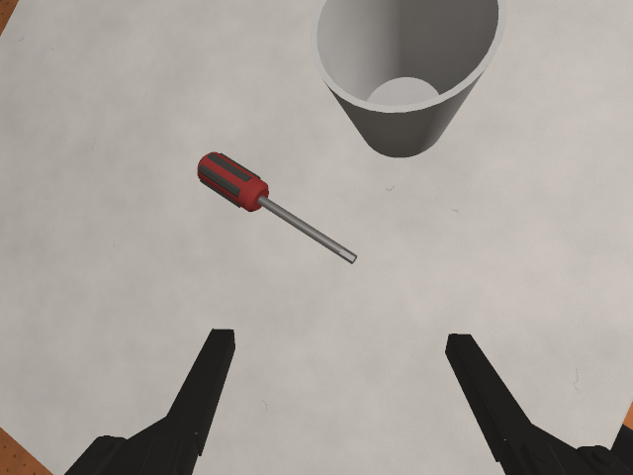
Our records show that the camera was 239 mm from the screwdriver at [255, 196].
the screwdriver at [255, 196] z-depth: 239 mm
